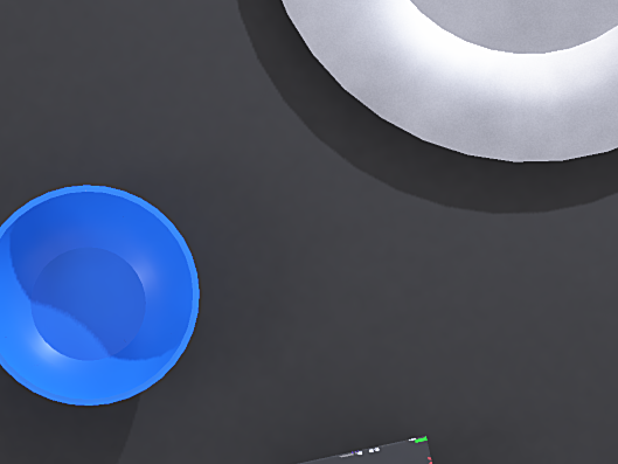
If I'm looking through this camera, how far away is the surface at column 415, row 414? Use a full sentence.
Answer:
The surface at column 415, row 414 sits 6.7 feet from the camera.
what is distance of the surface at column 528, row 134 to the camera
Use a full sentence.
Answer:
The z-distance from the camera to the surface at column 528, row 134 is 6.8 feet.
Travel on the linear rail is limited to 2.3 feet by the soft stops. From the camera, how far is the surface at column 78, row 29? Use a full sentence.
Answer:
The depth at the surface at column 78, row 29 is 6.8 feet.
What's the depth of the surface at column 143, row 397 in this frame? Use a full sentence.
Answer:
The range from the camera to the surface at column 143, row 397 is 6.7 feet.
